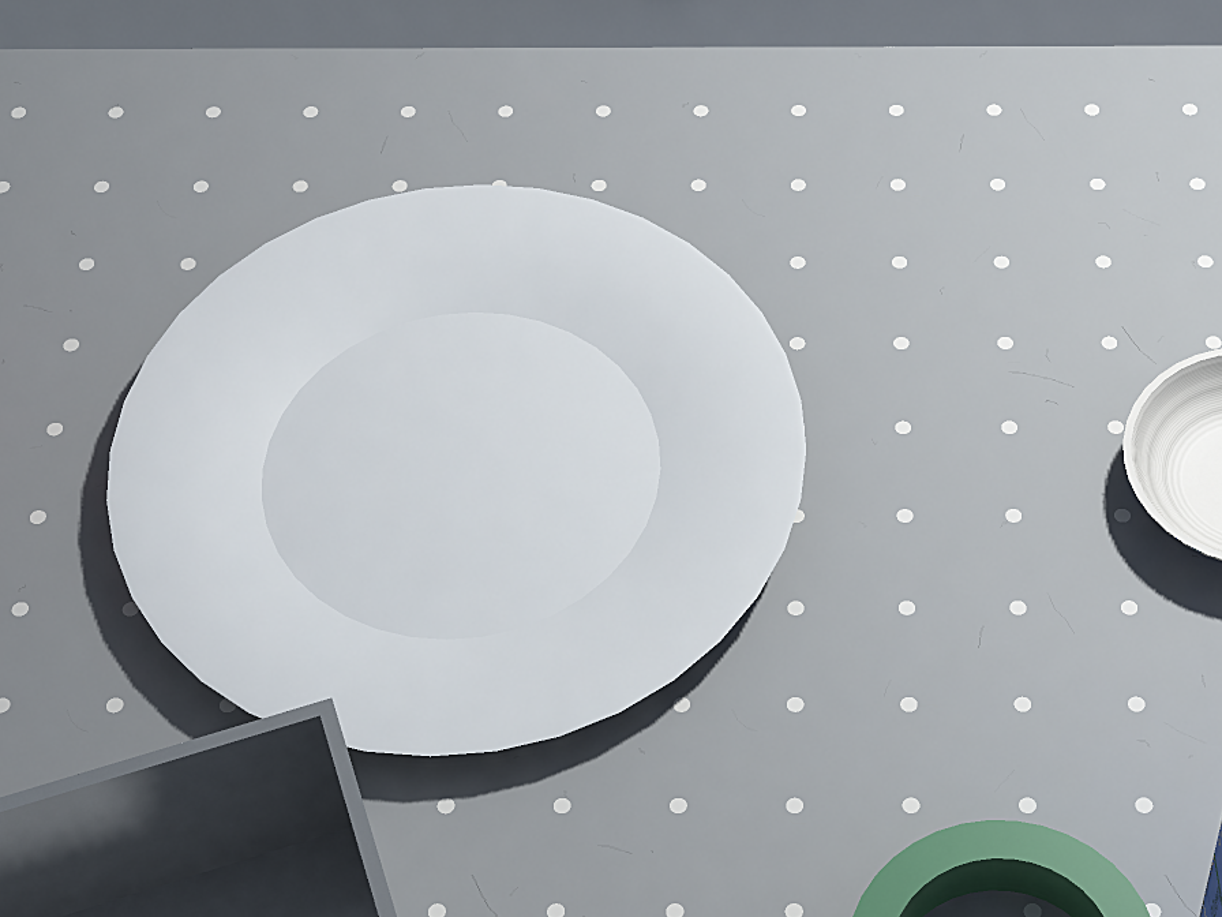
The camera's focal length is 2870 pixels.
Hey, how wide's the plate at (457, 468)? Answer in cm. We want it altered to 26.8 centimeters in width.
26.3 centimetres.
